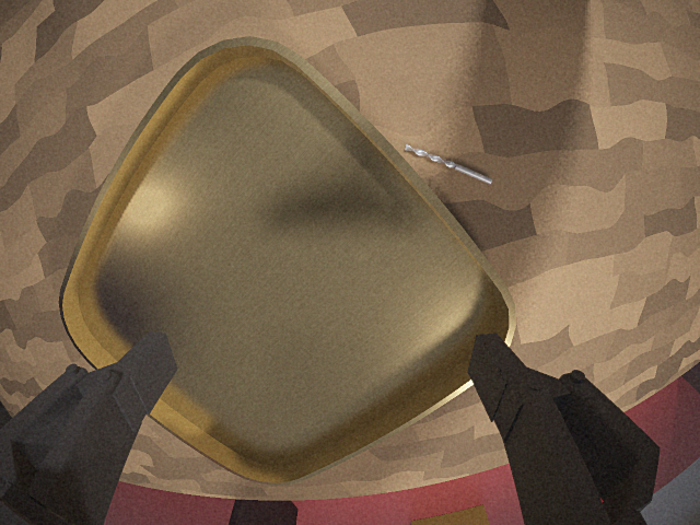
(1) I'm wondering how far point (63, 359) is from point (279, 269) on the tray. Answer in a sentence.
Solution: The distance from point (279, 269) on the tray to point (63, 359) is 28.7 cm.
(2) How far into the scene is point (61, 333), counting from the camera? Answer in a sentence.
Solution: Point (61, 333) sits 21.9 cm from the camera.
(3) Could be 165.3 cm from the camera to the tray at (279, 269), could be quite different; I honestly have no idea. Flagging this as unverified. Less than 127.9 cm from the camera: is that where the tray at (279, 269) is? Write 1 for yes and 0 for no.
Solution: 1
